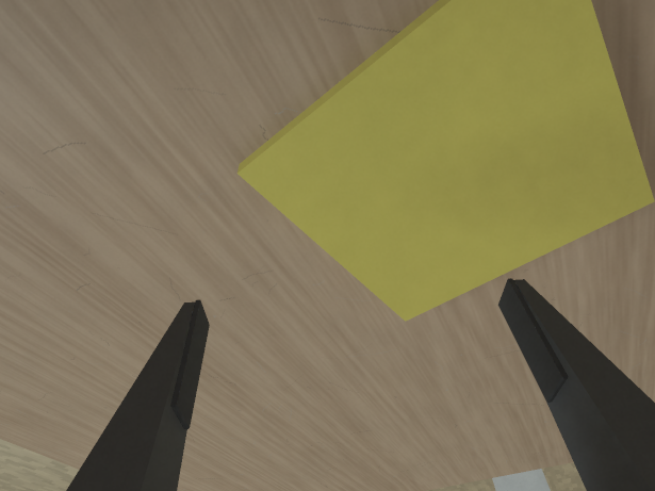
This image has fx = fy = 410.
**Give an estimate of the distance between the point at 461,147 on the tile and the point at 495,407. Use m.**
0.211

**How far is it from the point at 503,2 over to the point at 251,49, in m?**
0.069

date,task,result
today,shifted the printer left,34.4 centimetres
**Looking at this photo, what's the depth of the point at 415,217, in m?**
0.154

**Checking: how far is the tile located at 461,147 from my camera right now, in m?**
0.135

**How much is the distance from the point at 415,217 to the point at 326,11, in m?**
0.077

